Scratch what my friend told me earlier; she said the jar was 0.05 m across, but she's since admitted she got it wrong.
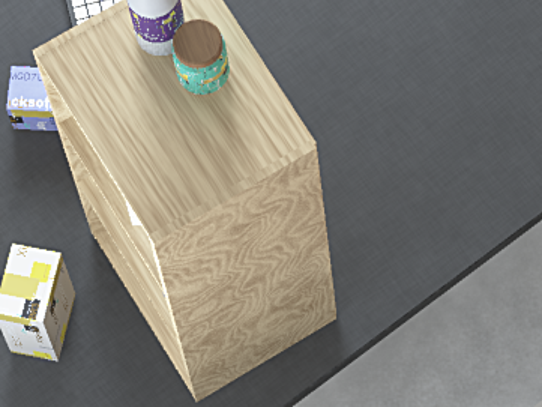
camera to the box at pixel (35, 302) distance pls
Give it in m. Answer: around 4.24 m
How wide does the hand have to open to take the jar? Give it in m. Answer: around 0.06 m
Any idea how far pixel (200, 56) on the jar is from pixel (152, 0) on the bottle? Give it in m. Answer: around 0.09 m
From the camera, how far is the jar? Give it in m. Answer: around 3.75 m
